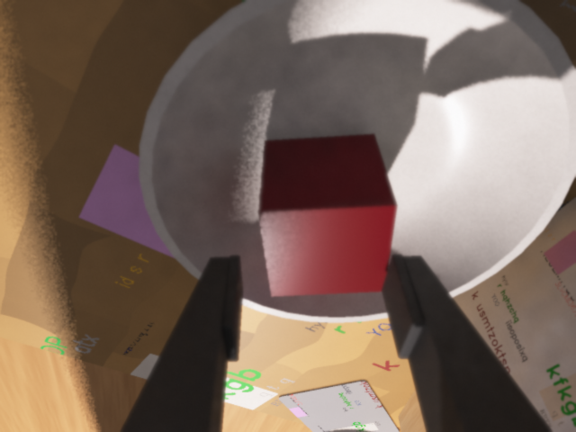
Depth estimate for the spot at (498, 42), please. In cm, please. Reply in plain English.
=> 8 centimetres from the camera.
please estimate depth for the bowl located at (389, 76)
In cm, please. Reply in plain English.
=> 10 centimetres, roughly.
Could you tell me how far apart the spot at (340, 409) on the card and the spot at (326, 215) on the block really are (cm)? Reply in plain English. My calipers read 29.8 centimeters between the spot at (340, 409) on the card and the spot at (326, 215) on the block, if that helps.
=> 29.8 centimetres
